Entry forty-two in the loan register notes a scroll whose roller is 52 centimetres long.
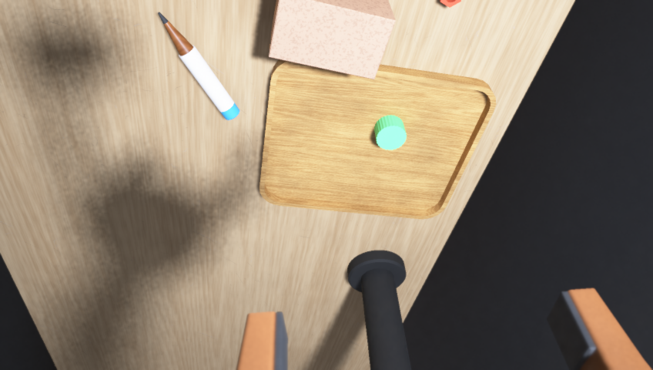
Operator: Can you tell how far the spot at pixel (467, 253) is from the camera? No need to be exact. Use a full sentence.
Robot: The spot at pixel (467, 253) sits 120 centimetres from the camera.
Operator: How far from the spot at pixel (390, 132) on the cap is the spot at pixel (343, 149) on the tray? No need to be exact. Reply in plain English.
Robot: Straight-line distance, the spot at pixel (343, 149) on the tray to the spot at pixel (390, 132) on the cap: 7 centimetres.
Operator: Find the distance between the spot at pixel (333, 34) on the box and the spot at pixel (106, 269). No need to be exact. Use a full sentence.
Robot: The spot at pixel (333, 34) on the box and the spot at pixel (106, 269) are 53 centimetres apart.
